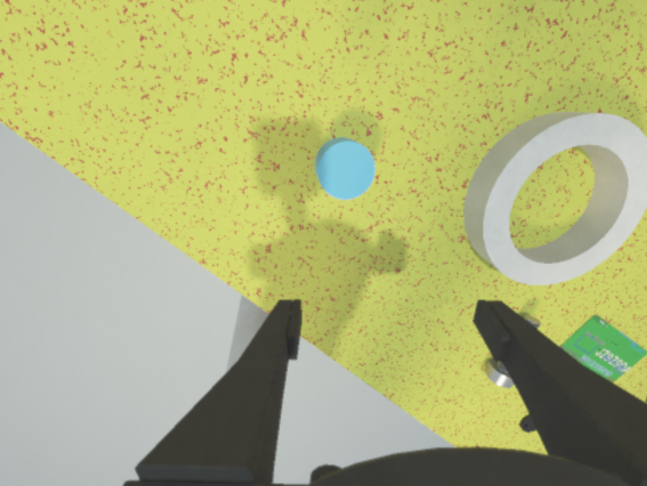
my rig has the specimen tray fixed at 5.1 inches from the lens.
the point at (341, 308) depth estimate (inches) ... 10
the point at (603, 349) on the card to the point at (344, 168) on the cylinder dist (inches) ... 12
